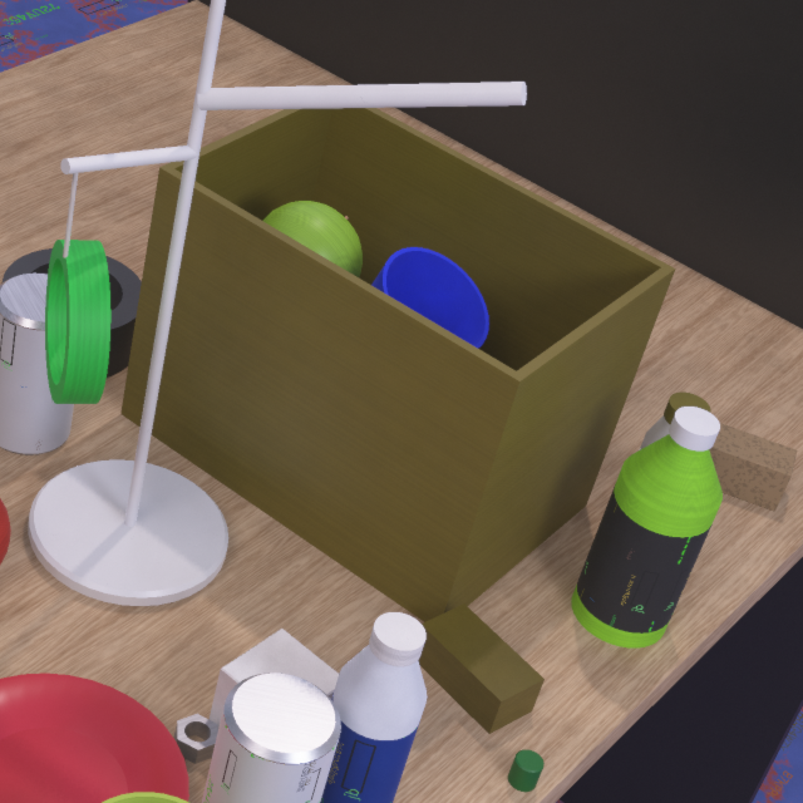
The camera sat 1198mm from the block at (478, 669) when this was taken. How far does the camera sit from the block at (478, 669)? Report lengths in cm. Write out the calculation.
Depth ≈ 119.8 cm (your figure)
So the depth is 119.8 cm.
